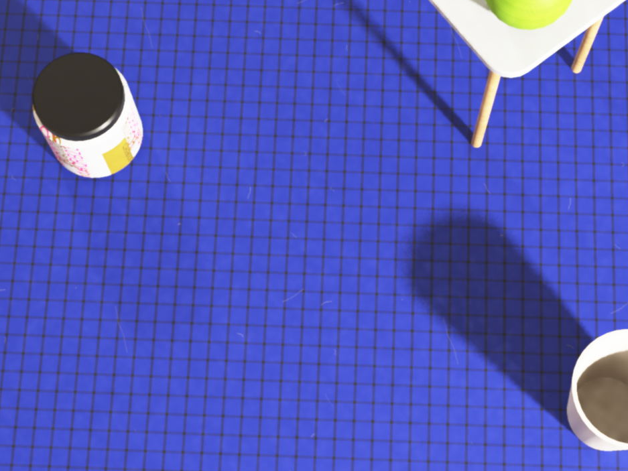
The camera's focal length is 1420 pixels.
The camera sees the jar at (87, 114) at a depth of 116.3 cm.
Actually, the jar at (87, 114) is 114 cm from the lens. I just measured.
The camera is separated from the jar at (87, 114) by 114 cm.
